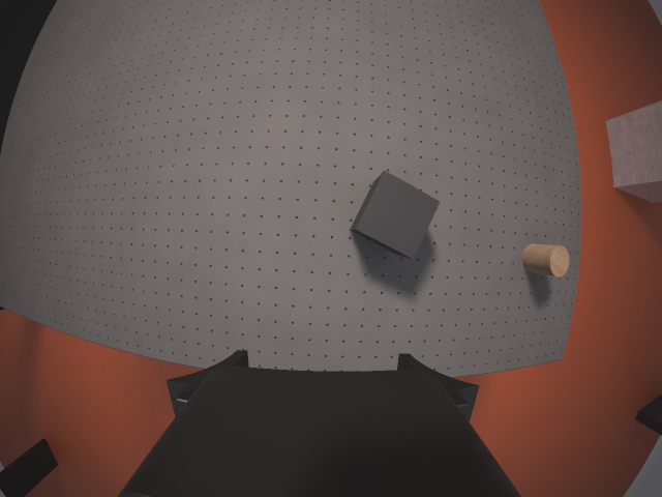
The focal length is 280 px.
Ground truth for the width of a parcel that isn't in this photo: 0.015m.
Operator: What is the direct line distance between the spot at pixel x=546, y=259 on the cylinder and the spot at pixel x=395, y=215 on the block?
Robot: 0.165m.
